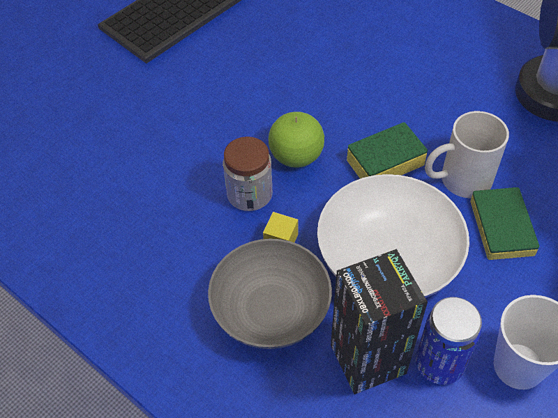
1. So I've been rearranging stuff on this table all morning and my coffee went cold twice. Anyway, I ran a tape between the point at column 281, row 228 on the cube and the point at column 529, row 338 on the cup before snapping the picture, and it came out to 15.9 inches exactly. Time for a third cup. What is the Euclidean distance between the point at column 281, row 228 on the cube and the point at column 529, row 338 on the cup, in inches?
15.9 inches
